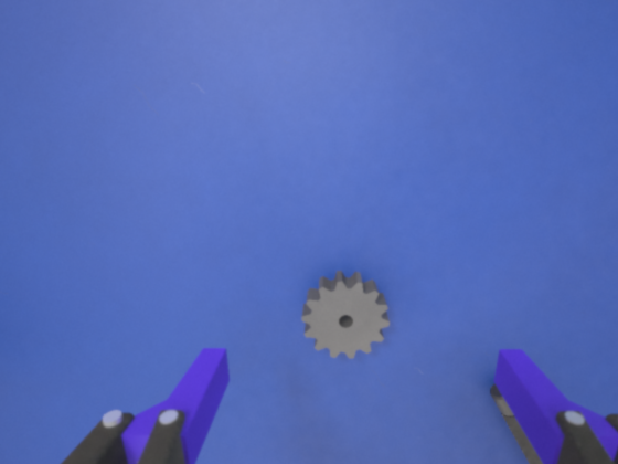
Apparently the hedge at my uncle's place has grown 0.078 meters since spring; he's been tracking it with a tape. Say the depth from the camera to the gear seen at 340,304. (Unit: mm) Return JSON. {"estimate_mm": 179}
